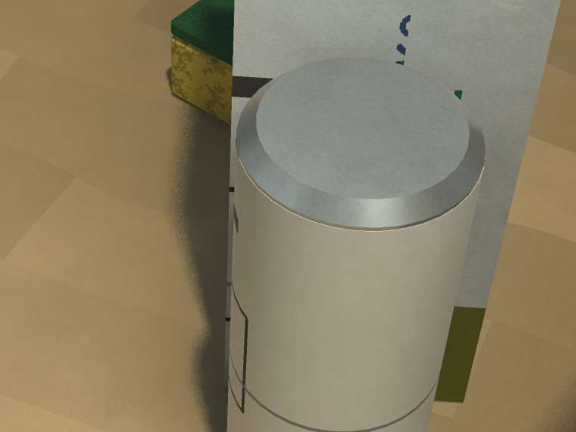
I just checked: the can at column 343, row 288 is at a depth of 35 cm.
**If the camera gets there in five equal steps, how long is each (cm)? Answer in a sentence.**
Going by the figure you gave, it's 7 centimetres.

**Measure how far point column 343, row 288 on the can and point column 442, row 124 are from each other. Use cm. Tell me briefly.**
Straight line: 5.1 centimetres.

